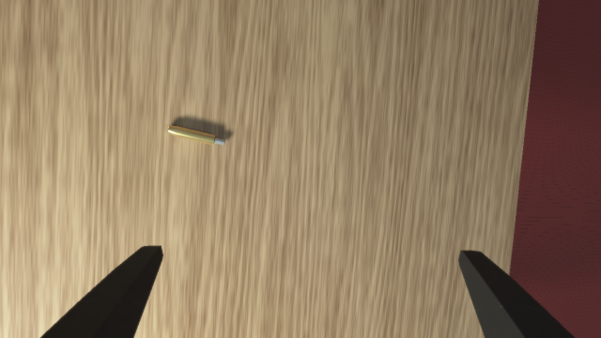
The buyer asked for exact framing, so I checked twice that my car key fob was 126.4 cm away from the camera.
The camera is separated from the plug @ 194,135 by 36.4 cm.
